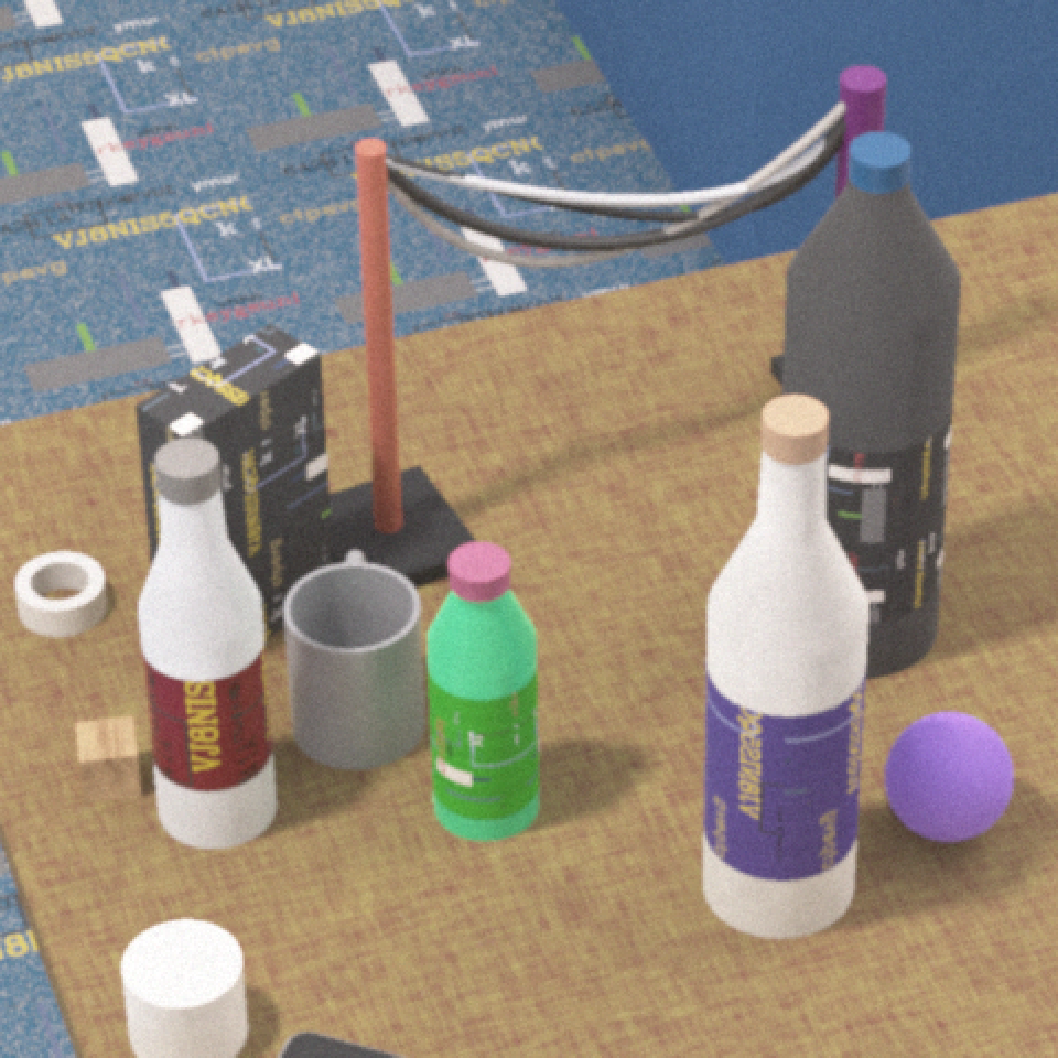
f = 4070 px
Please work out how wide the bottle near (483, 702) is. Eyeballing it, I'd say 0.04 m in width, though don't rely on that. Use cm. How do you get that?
Distance: about 201.8 cm
Endpoints: (431, 693), (536, 691)
Apparent size = sqrt((536 - 431)^2 + (693 - 691)^2) = 105 px
Actual size = distance * apparent size / focal length = 201.8 * 105 / 4070 = 5.2 cm
